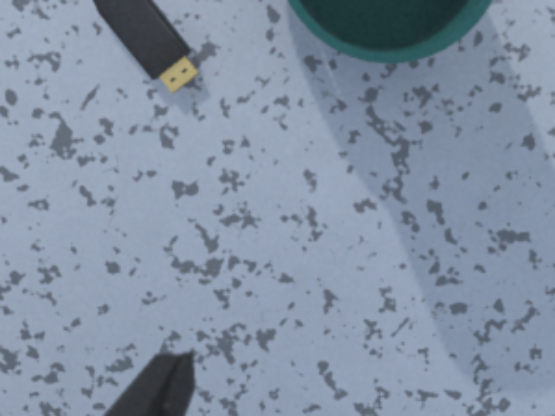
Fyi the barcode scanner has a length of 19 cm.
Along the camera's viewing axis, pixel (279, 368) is 30.6 cm out.
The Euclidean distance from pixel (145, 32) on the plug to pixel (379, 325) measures 16.4 cm.
